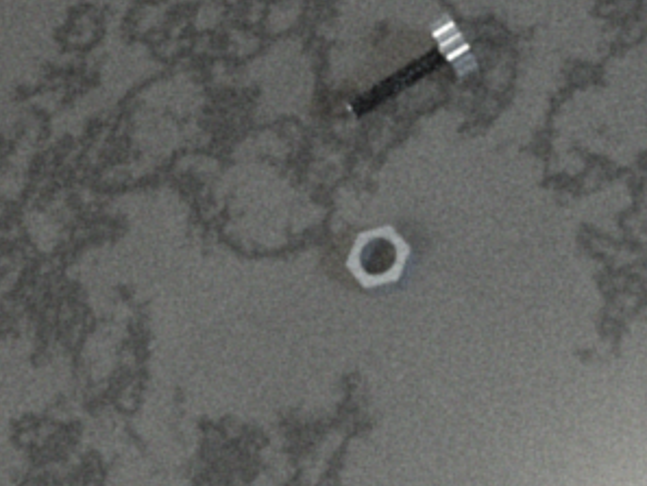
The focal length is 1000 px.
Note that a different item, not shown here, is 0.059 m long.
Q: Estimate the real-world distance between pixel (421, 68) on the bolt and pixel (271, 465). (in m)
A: The direct distance between pixel (421, 68) on the bolt and pixel (271, 465) works out to 0.116 m.
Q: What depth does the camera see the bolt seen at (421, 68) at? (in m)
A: The bolt seen at (421, 68) has a depth from the camera of 0.28 m.
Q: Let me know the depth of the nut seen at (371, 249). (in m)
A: The z-distance from the camera to the nut seen at (371, 249) is 0.274 m.
